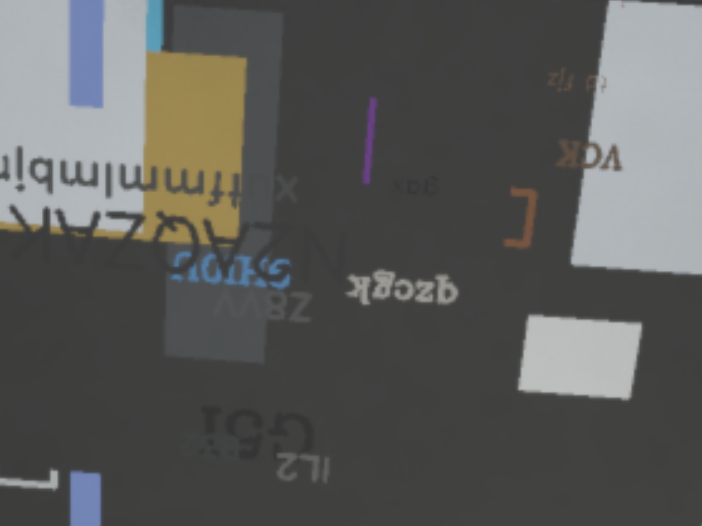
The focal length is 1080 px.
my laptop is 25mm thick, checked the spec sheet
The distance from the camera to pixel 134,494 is 157mm.
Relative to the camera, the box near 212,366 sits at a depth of 152mm.
